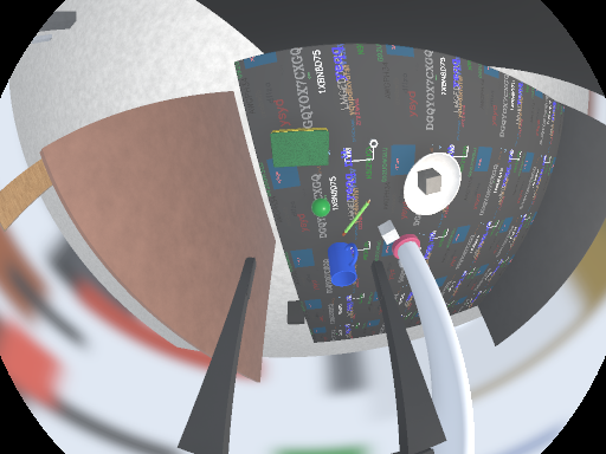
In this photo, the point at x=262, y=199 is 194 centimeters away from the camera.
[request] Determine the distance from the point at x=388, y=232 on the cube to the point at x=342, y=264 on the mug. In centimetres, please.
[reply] 18
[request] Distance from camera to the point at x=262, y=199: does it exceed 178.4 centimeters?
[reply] yes
